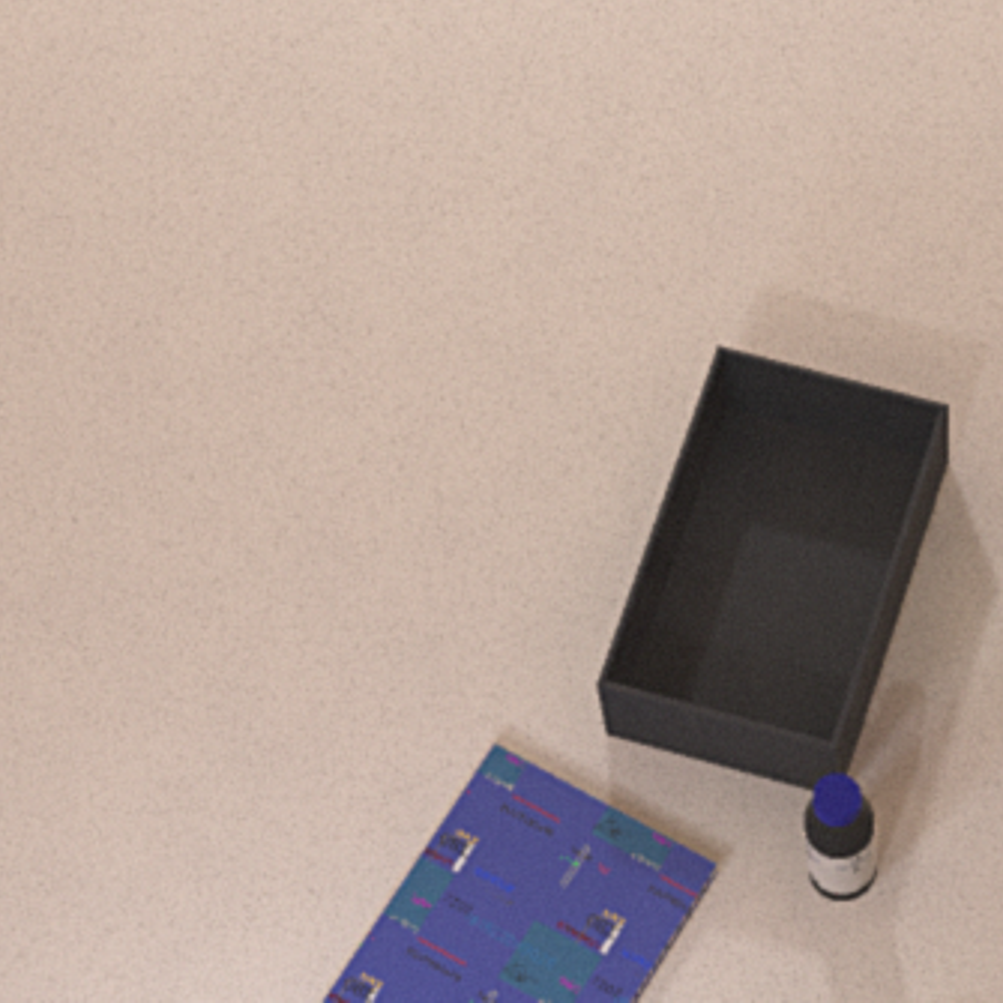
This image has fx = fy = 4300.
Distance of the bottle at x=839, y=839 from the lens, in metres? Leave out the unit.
2.65
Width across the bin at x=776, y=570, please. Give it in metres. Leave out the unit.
0.17
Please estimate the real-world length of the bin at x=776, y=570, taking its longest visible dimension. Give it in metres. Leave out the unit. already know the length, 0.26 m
0.26
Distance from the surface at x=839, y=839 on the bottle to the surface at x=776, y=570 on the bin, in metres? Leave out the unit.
0.24
